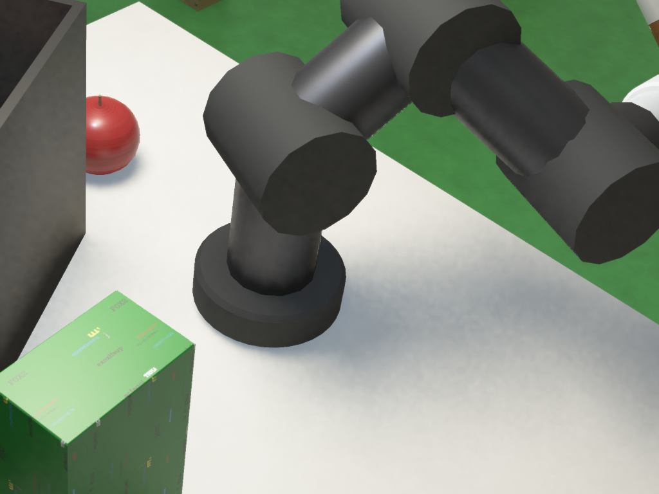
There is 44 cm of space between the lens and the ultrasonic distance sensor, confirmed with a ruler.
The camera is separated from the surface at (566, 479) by 89.6 cm.
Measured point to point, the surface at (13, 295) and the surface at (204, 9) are 200.1 cm apart.
